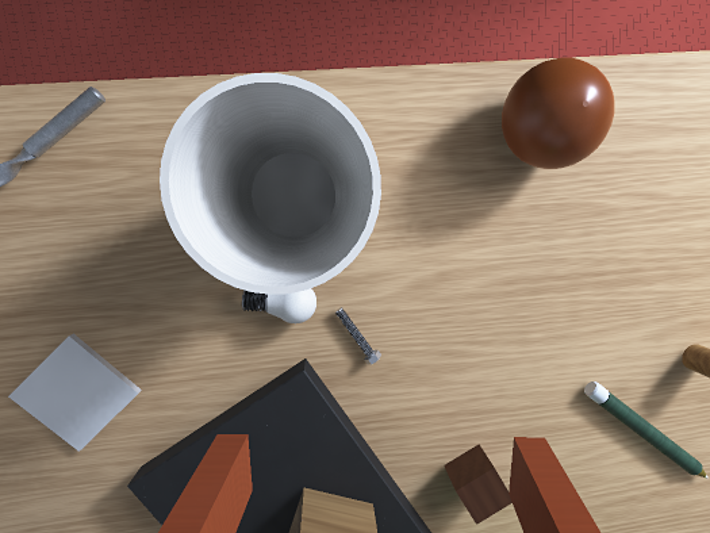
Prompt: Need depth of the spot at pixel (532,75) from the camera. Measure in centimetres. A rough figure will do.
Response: 23

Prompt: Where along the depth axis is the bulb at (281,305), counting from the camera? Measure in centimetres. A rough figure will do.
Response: 25

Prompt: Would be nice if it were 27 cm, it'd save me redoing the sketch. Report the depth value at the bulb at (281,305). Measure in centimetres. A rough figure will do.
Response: 25

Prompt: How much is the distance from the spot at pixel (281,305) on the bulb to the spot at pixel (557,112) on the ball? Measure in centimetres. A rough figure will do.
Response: 17

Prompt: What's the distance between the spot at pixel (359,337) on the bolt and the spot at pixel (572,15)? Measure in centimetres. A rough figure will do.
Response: 97

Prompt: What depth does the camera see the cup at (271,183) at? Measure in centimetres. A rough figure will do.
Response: 26

